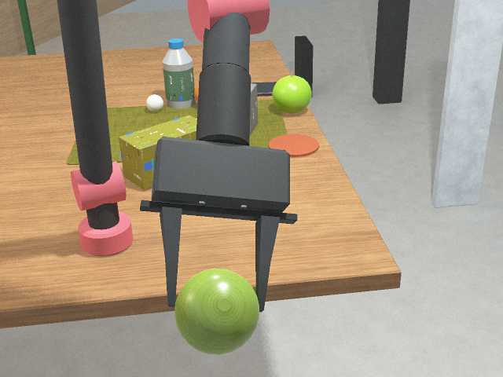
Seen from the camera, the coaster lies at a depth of 1162 mm.
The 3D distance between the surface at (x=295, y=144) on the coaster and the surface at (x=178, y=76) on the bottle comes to 308 mm.
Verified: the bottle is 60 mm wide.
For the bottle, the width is 60 mm.
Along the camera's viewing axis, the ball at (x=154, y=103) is 1306 mm out.
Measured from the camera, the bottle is 1309 mm away.
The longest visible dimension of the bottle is 140 mm.
